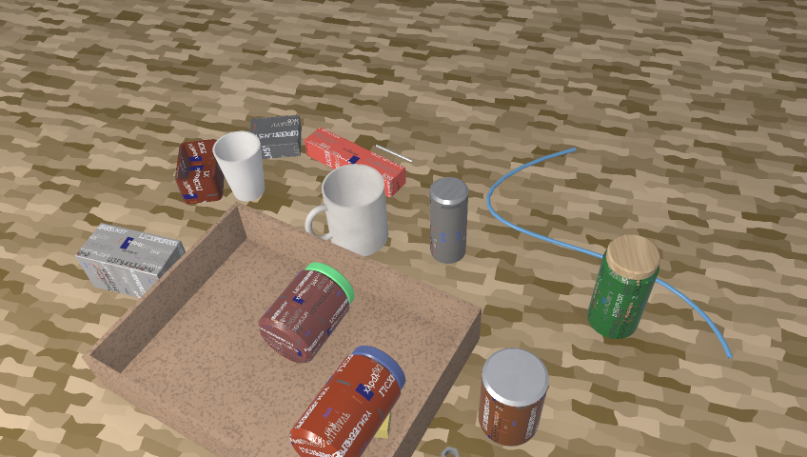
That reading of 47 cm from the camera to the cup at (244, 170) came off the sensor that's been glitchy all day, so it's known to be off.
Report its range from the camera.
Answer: ~106 cm
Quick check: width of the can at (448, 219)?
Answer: ~5 cm
